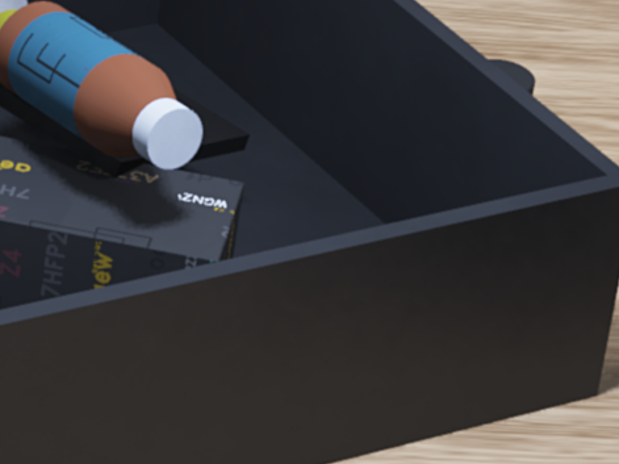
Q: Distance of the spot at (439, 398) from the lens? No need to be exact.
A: About 7ft.
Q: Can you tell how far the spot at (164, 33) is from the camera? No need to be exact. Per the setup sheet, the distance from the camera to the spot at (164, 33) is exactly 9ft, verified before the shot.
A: 9ft.
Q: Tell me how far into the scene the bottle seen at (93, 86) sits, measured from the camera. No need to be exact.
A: About 8ft.
